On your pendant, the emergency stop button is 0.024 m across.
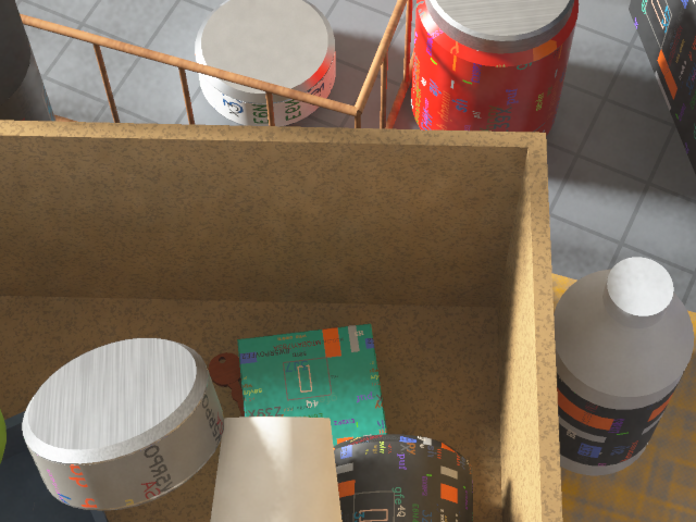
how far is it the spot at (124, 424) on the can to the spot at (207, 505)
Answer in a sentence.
It comes to 0.158 m.

